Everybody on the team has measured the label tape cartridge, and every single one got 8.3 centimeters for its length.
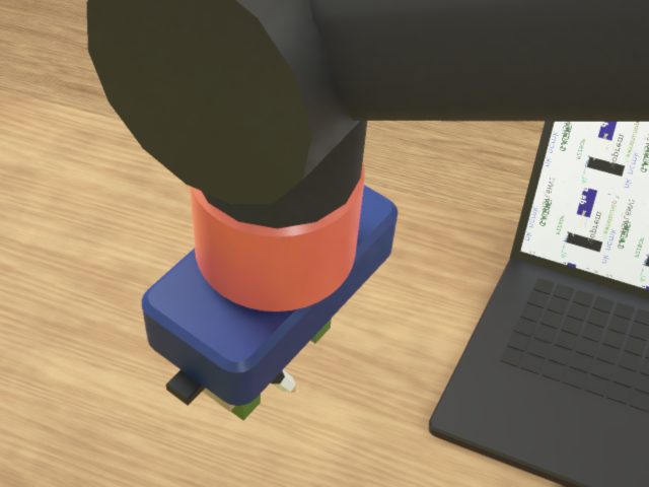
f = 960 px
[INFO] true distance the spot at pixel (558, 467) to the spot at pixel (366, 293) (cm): 25.2
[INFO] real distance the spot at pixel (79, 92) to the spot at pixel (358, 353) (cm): 186.4
